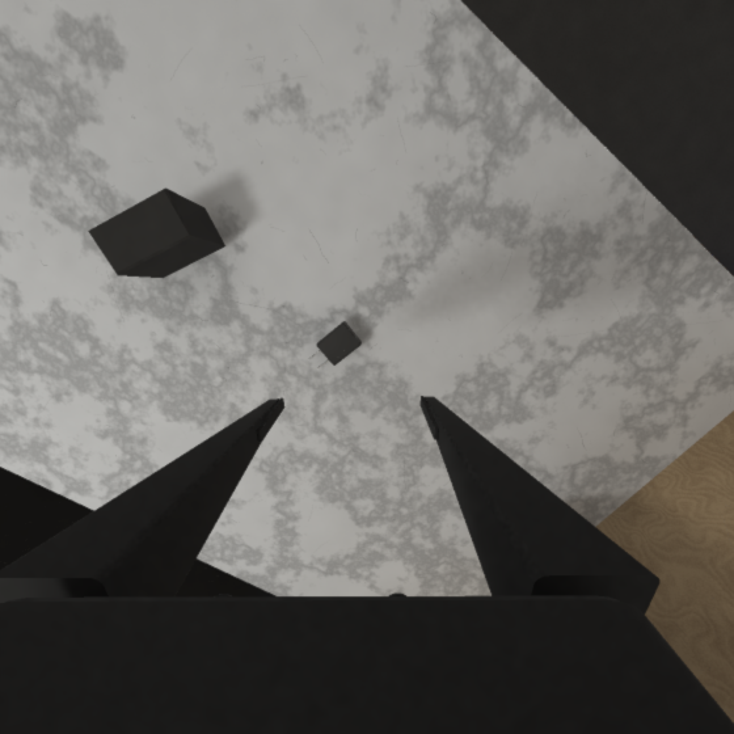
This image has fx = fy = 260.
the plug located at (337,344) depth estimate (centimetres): 25.5
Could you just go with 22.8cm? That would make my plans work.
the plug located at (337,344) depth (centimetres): 25.5
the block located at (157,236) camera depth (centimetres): 19.7
